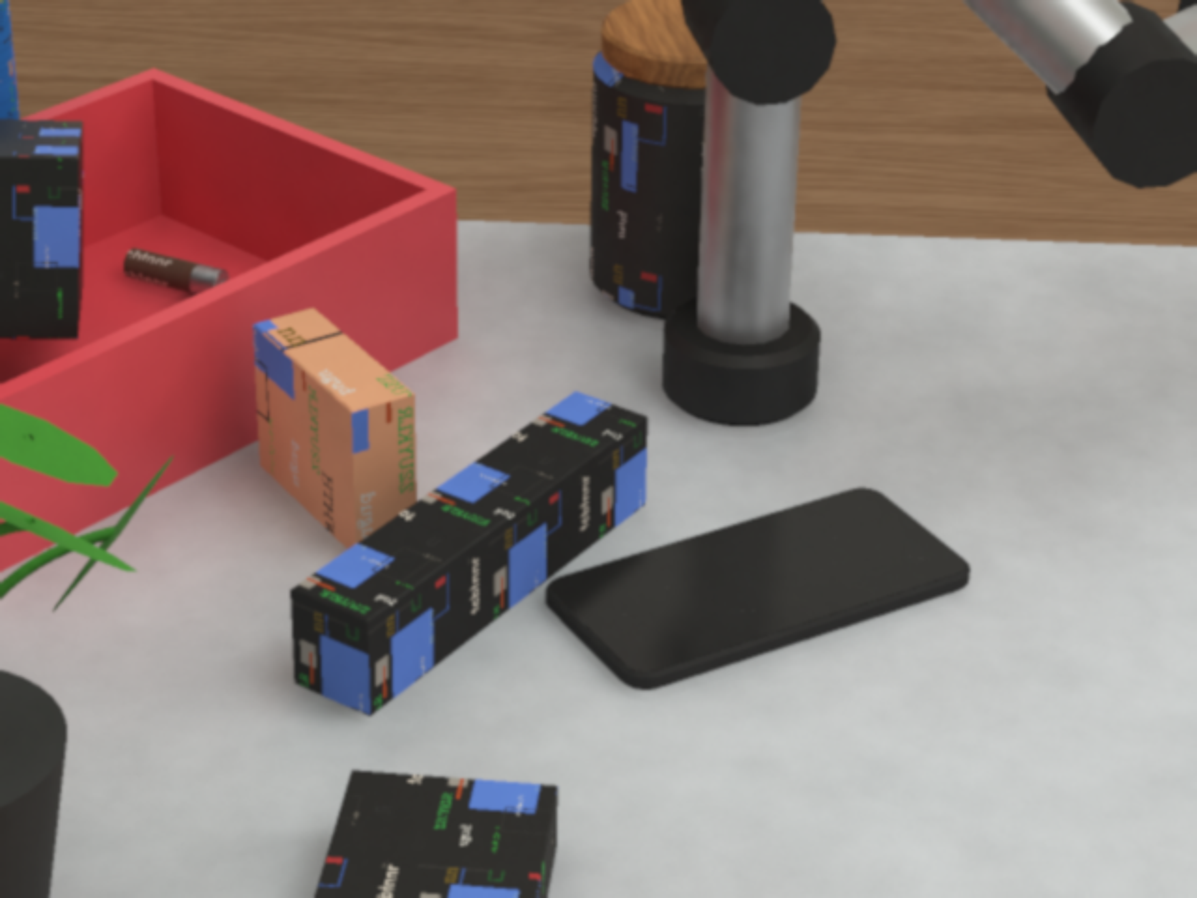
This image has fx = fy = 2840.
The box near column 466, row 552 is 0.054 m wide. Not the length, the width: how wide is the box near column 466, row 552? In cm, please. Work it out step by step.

True span ≈ 5.4 cm, as given
So the width is 5.4 cm.
